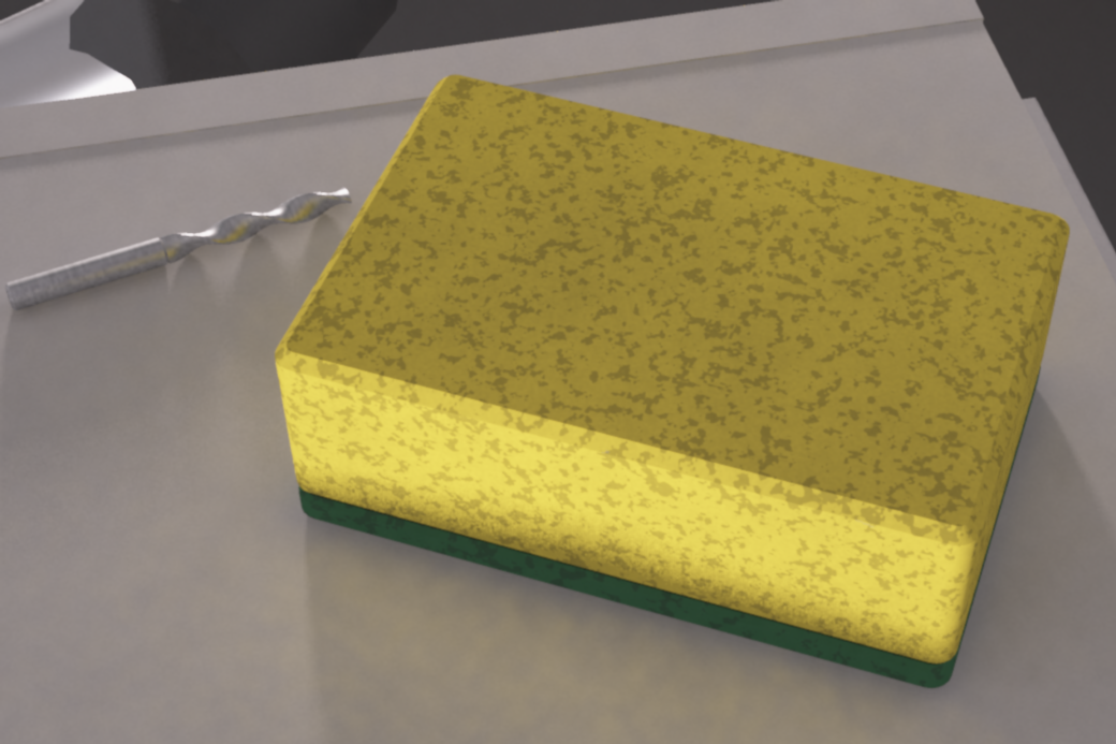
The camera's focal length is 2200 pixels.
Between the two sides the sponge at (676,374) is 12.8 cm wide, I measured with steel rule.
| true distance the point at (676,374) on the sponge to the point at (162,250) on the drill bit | 13.3 cm |
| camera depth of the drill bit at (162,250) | 45.8 cm |
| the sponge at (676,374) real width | 12.8 cm |
